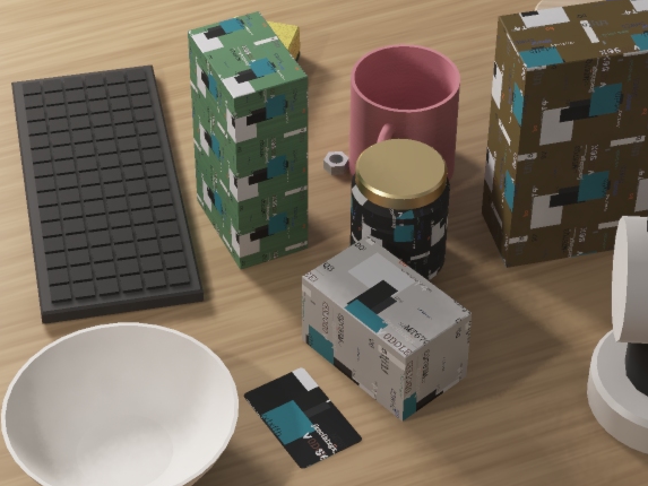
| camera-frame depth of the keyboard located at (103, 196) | 5 ft. |
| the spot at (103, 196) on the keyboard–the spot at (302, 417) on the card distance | 0.9 ft. |
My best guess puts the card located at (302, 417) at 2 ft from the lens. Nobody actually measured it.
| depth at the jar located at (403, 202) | 4.6 ft. |
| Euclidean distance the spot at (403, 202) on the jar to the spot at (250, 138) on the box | 0.4 ft. |
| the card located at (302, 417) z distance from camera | 4.5 ft. |
